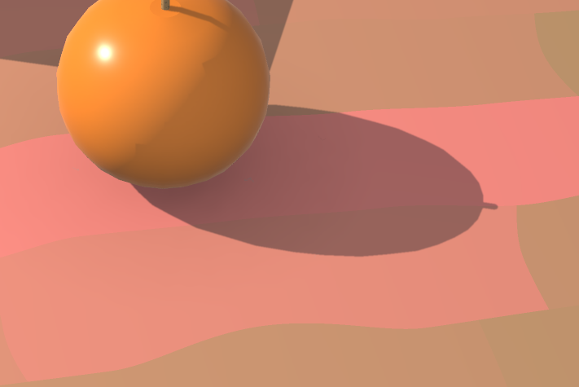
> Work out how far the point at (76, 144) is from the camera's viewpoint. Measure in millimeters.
It's 645 millimeters away.
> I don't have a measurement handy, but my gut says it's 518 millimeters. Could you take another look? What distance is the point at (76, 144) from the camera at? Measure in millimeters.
It's about 645 millimeters away.
